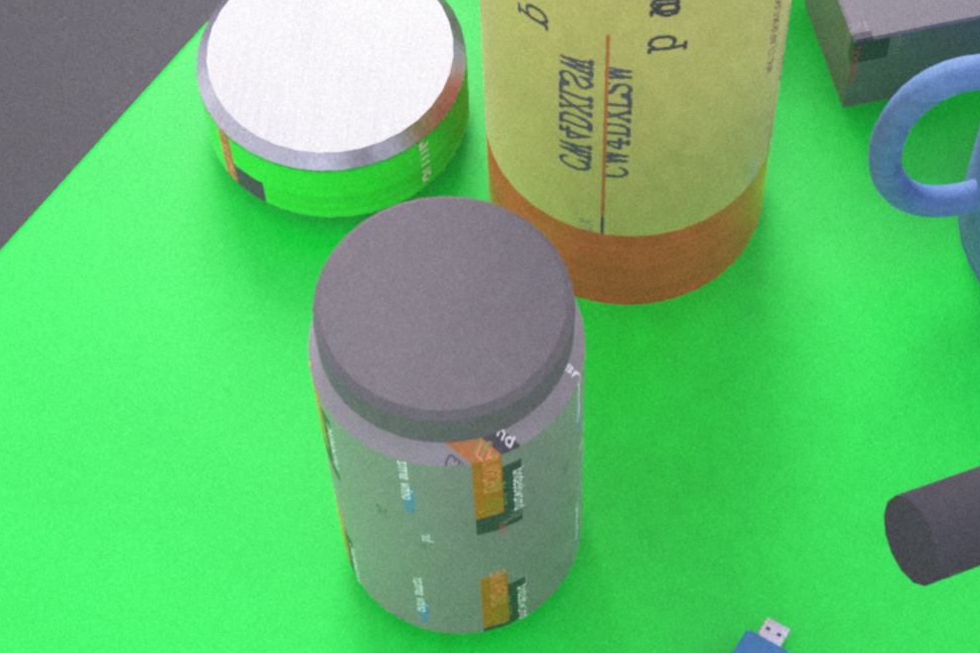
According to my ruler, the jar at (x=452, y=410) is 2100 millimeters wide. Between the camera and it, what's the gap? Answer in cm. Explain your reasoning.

2100 millimeters can't be right, so I'll go by the picture.
True span: about 6.8 cm
Edge pixels: (318, 412), (583, 417)
Apparent span = sqrt((583 - 318)^2 + (417 - 412)^2) = 265 px
Focal length: about 2280 px
Distance from the camera = focal length * true span / apparent span = 2280 * 6.8 / 265 = 58.5 cm
